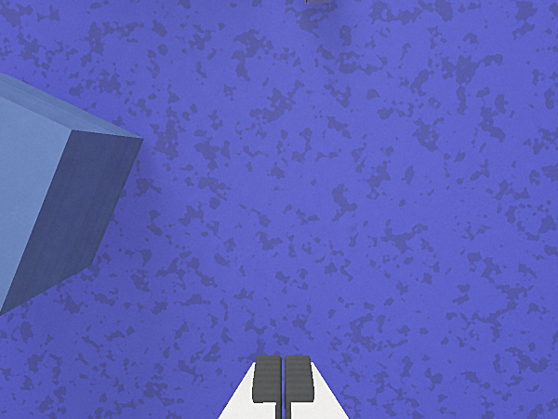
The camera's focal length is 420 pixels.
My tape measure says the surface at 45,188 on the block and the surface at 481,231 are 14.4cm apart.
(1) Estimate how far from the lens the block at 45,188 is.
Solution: about 10.4cm
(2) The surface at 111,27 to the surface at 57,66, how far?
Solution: about 2.4cm
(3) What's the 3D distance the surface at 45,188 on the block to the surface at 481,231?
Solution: 14.4cm
